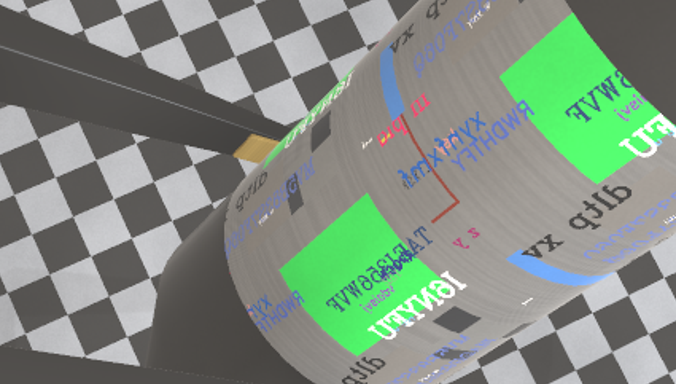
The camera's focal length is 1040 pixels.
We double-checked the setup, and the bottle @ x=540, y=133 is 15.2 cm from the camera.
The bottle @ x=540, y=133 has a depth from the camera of 15.2 cm.
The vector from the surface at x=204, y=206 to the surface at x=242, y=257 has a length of 12.9 cm.
